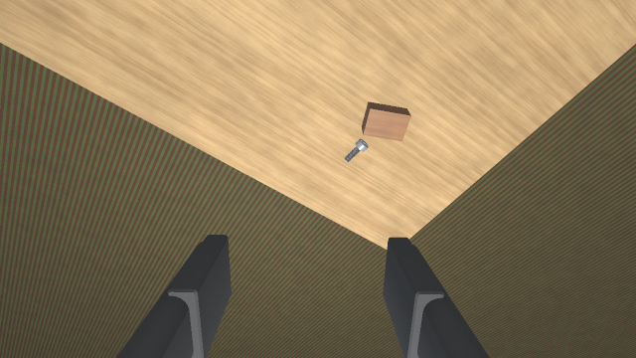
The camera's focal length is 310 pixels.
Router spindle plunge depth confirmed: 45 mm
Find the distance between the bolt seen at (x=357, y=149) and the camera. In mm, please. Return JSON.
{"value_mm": 384}
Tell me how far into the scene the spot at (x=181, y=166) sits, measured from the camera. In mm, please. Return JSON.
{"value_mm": 1463}
